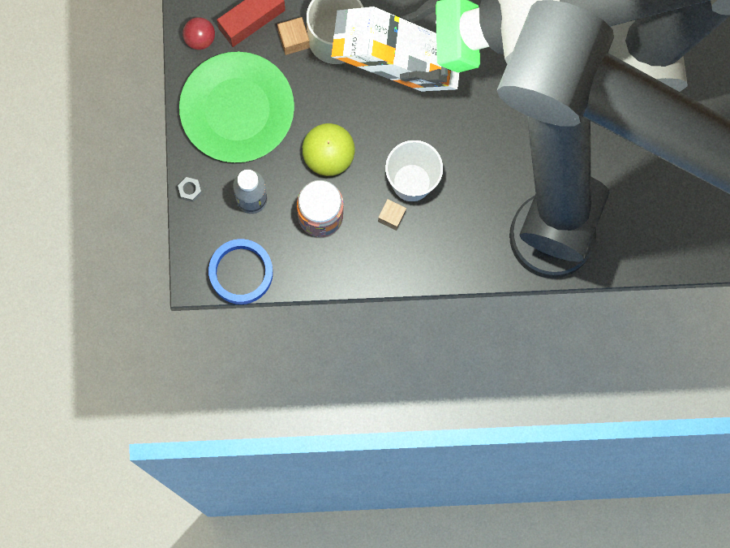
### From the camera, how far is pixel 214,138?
2.76 metres

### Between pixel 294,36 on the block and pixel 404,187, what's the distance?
0.29 metres

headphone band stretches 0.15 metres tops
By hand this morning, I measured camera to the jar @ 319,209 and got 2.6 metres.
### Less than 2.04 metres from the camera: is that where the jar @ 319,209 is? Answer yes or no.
no

